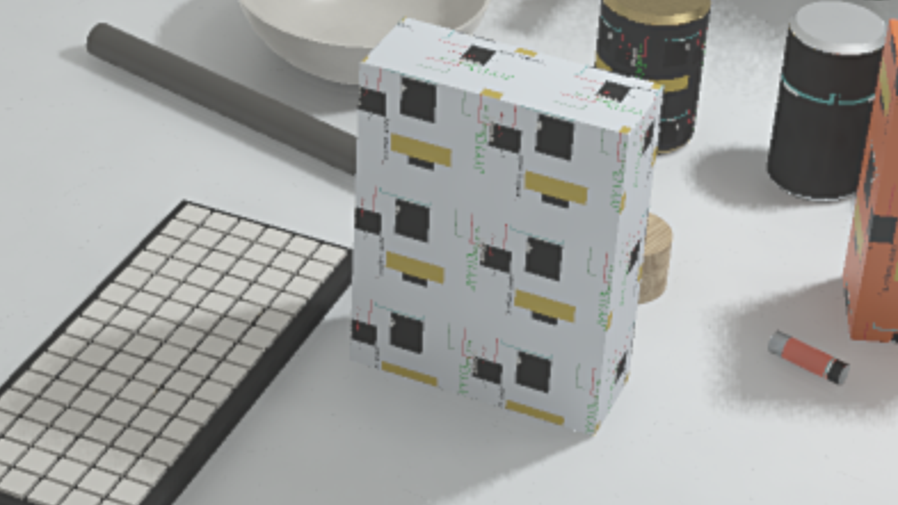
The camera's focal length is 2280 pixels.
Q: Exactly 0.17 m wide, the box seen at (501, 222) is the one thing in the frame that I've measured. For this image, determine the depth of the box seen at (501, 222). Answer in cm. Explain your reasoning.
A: Physical span ≈ 17.0 cm (from the question)
Opposite edges: (356, 209), (644, 244)
Span in the image = √((644 - 356)² + (244 - 209)²) = 290 px
Distance = focal length · physical span / span in the image = 2280 · 17.0 / 290 = 133.7 cm
